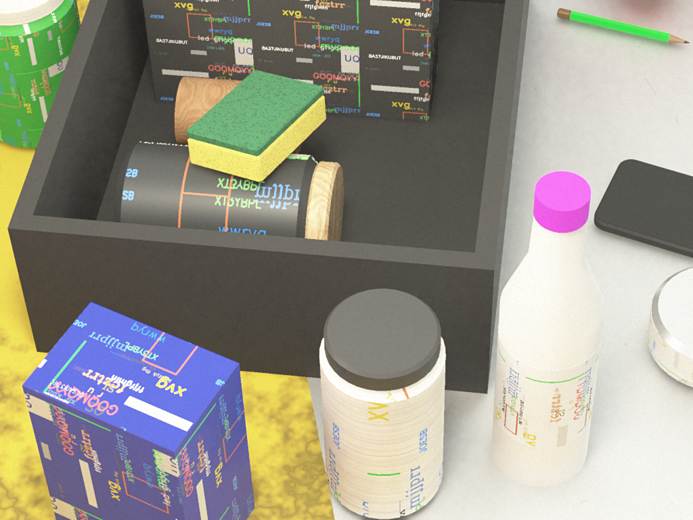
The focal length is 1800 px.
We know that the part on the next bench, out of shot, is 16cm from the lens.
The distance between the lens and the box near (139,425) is 97.6cm.
